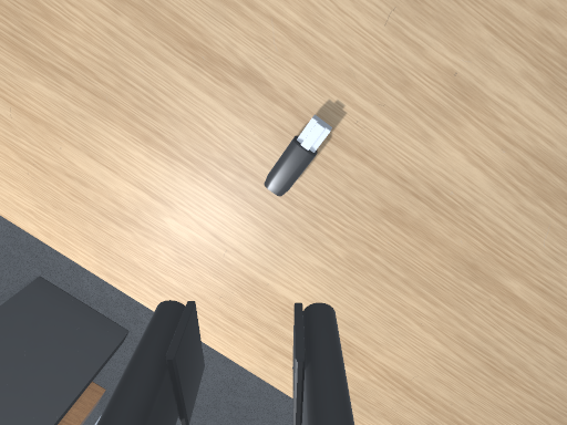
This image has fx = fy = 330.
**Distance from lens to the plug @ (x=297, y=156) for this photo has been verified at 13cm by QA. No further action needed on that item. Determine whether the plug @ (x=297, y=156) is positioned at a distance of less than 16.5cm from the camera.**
Yes

